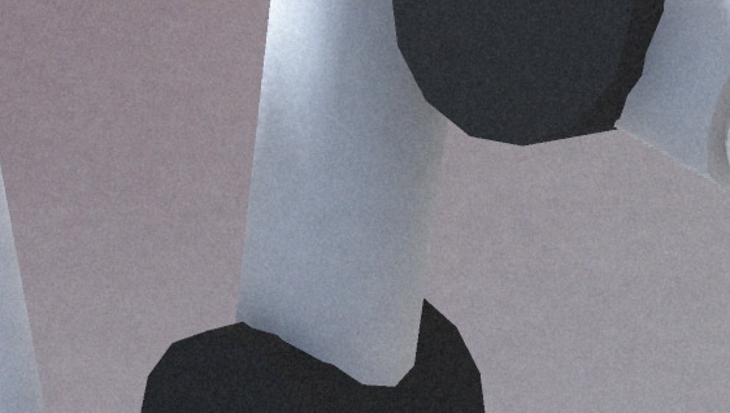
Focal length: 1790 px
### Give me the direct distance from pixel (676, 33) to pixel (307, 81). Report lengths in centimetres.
14.5 centimetres

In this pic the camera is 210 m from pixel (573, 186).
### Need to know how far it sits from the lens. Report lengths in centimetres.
It looks closer to 211.9 centimetres, so I'd double-check that 210 m.

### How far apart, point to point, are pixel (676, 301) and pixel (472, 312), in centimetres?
20.4 centimetres

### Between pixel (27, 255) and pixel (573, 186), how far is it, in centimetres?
72.4 centimetres

